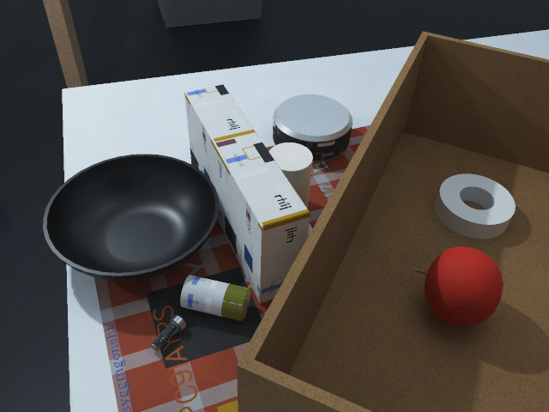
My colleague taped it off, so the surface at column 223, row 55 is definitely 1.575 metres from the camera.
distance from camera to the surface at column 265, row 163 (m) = 0.309
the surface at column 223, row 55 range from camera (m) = 1.575
